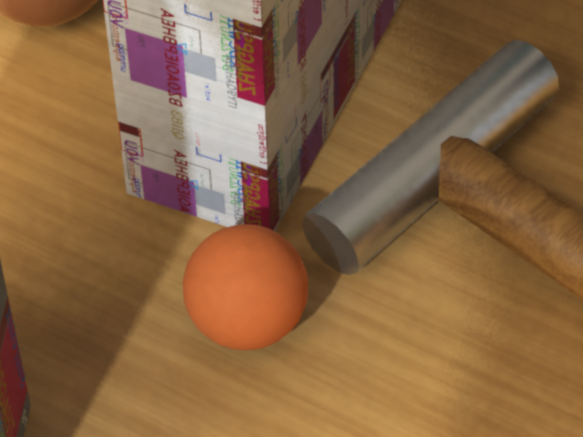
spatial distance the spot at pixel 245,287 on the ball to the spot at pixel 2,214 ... 12 cm
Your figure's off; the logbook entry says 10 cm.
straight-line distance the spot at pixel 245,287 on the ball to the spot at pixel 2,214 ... 10 cm
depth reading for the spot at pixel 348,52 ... 68 cm
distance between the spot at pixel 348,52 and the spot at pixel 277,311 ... 10 cm
